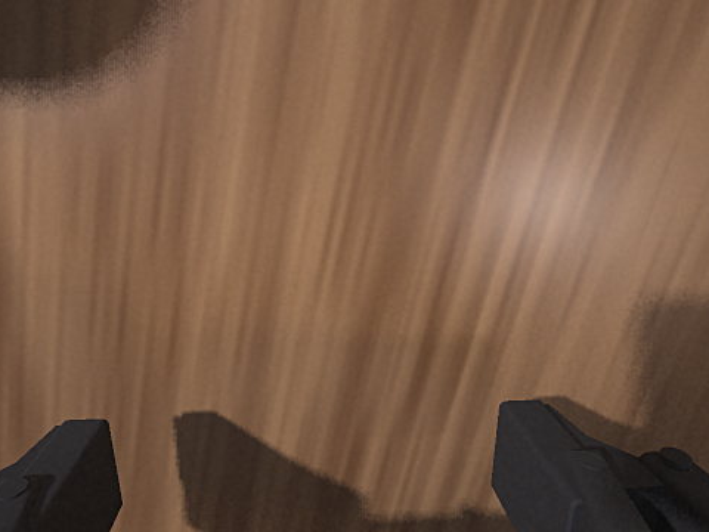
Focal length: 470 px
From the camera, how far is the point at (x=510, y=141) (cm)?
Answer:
The point at (x=510, y=141) sits about 10.9 centimeters away.
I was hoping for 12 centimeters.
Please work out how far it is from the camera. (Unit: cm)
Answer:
10.9 centimeters or so.
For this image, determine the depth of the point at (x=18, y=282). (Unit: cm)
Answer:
The camera is 10.8 centimeters from the point at (x=18, y=282).
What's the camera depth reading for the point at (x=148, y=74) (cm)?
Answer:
Depth: 9.9 centimeters.
